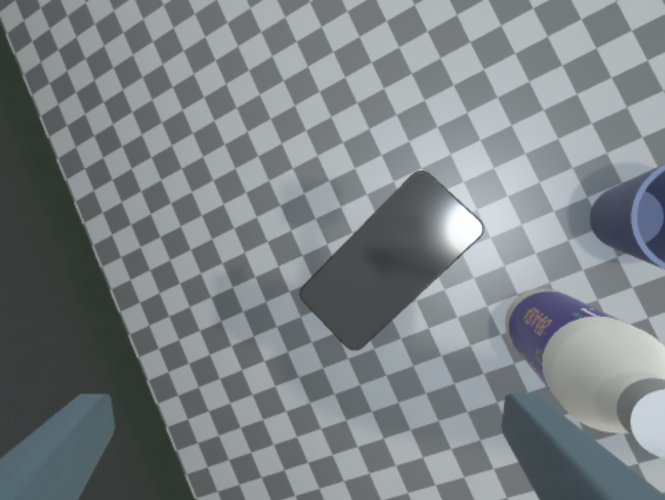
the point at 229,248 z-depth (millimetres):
417
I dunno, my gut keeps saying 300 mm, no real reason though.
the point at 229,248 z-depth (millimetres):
417
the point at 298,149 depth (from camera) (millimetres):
399
